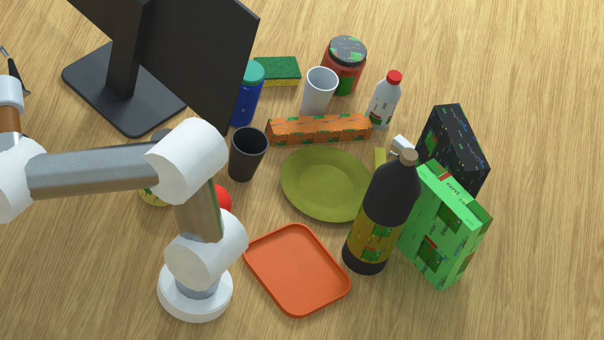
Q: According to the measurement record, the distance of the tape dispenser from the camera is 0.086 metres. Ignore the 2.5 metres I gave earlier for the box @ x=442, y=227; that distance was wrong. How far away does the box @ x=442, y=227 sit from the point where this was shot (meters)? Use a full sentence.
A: The camera sees the box @ x=442, y=227 at a depth of 2.58 metres.
